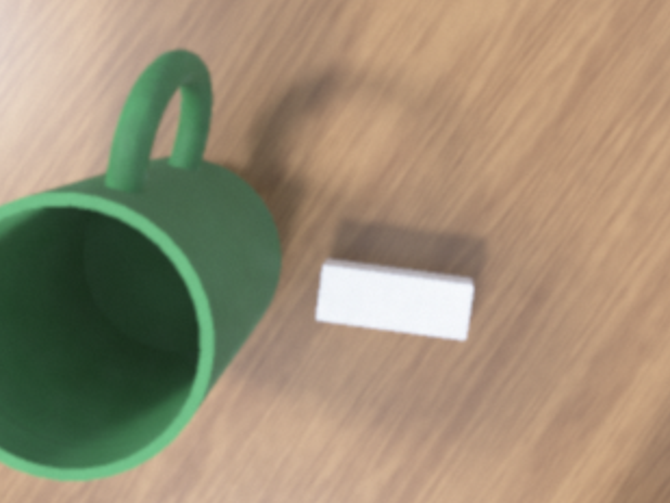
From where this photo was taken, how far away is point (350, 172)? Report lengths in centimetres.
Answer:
About 34.9 centimeters
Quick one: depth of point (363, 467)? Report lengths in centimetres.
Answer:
About 36.6 centimeters
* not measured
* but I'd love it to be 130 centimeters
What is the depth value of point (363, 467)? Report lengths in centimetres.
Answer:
About 36.6 centimeters
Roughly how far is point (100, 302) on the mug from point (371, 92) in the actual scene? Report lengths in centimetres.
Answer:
About 11.8 centimeters
